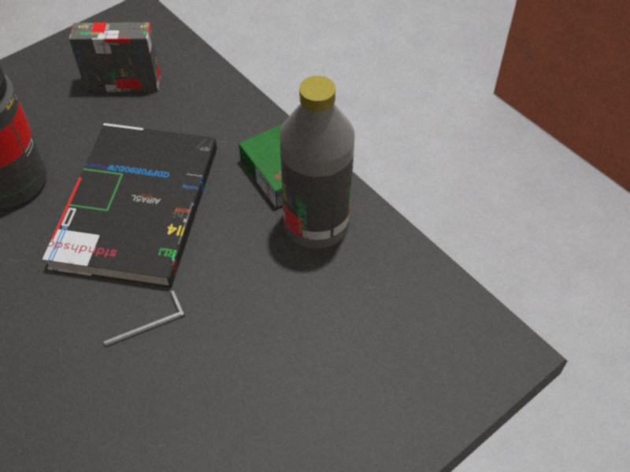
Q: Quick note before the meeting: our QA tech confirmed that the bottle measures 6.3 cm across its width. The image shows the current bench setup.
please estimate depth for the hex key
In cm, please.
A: 71.6 cm
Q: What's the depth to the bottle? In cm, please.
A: 67.4 cm
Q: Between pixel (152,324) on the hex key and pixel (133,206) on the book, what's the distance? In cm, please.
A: 12.9 cm
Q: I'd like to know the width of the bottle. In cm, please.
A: 6.3 cm
